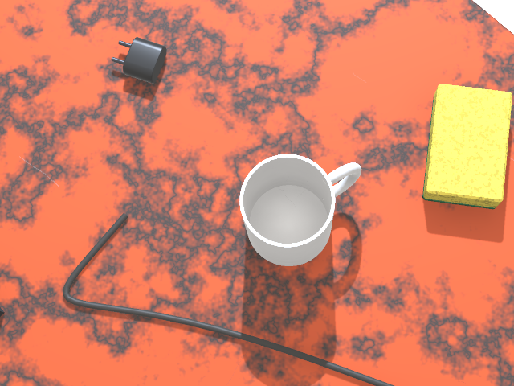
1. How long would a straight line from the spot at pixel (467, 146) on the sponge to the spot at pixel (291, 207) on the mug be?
Approximately 6.9 inches.
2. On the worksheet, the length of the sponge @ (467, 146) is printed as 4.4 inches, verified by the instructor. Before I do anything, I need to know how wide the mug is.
Approximately 3.3 inches.
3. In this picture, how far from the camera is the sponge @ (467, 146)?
Approximately 33.4 inches.
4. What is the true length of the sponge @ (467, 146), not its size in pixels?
4.4 inches.
